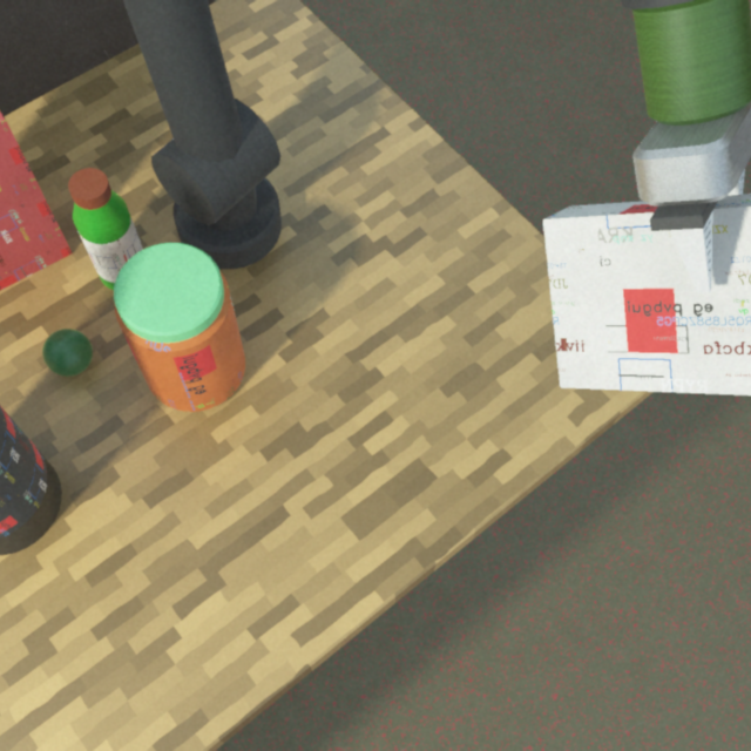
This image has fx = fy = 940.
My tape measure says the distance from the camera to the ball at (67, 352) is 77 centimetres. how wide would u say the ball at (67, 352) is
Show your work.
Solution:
Depth ≈ 77.0 cm, as given
Opposite edges: (42, 352), (92, 352)
Apparent span = 92 − 42 = 50 px
True span = depth × apparent span / focal length = 77.0 × 50 / 940 = 4.1 cm
